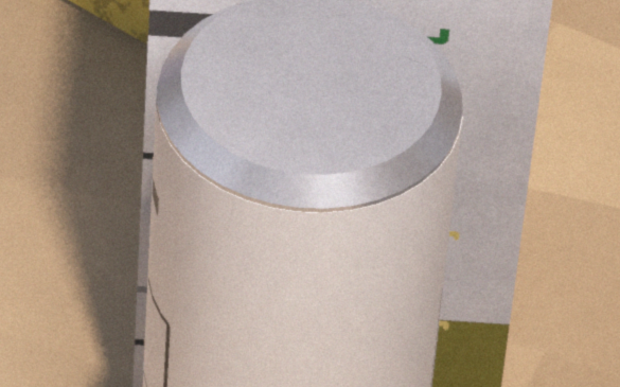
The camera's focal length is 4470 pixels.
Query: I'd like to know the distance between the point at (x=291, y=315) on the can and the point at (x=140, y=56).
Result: 20.1 centimetres.
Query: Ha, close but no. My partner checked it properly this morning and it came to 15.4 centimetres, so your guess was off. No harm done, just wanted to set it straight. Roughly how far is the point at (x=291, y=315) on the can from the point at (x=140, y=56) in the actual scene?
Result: 15.4 centimetres.
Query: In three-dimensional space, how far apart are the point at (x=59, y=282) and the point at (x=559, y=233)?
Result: 8.1 centimetres.
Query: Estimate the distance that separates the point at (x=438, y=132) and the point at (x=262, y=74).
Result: 2.5 centimetres.
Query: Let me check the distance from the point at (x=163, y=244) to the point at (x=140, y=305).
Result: 5.7 centimetres.
